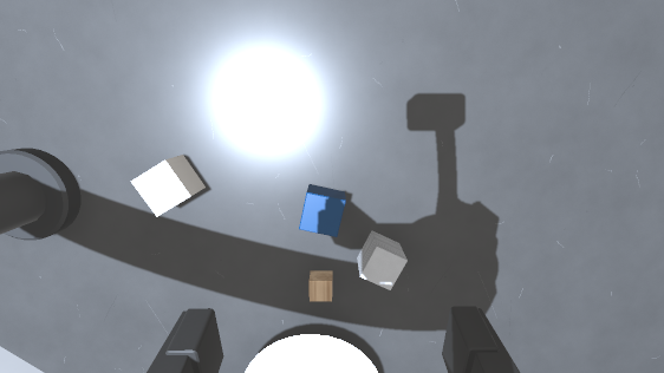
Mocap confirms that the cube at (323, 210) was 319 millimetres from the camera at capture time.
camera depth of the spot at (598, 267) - 370 millimetres
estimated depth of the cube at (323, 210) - 319 millimetres
